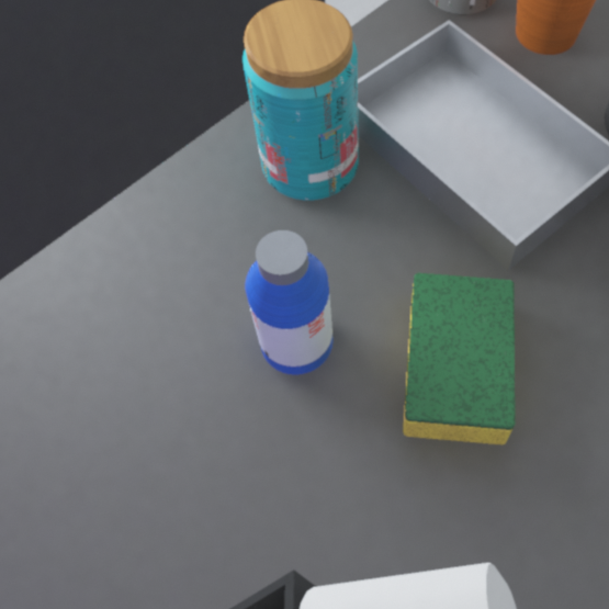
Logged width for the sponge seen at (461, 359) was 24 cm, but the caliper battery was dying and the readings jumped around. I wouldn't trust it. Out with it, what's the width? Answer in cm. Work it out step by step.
Depth ≈ 51.9 cm
Endpoints: (409, 355), (514, 362)
Size in the image = √((514 − 409)² + (362 − 355)²) = 105 px
Focal length ≈ 800 px
Actual size = depth × size in the image / focal length = 51.9 × 105 / 800 = 6.8 cm
